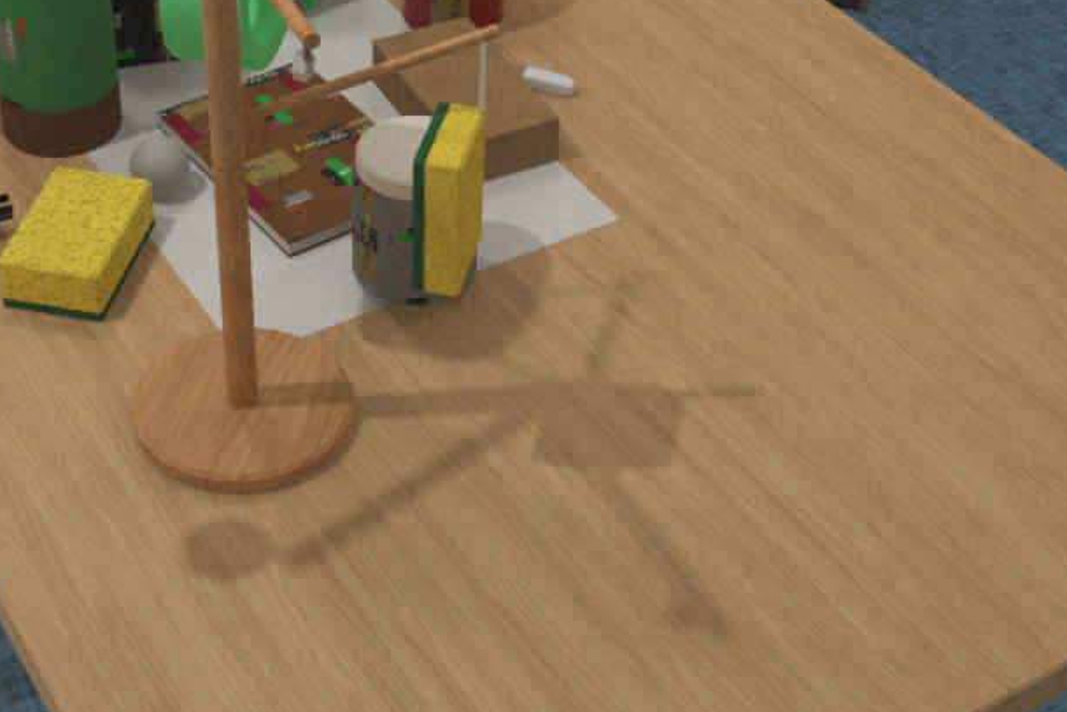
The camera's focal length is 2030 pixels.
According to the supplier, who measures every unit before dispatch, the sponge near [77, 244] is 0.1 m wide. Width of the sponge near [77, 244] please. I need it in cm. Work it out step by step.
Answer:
True span = 10.0 cm (your figure)
There's nothing to calculate: the width is 10.0 cm.
